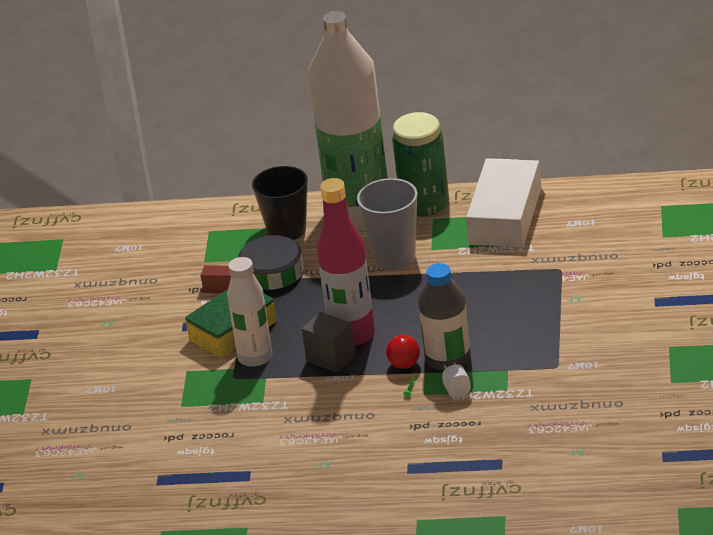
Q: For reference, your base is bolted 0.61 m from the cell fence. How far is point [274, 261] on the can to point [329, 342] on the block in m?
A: Approx. 0.21 m
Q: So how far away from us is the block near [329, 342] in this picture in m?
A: Approx. 3.64 m
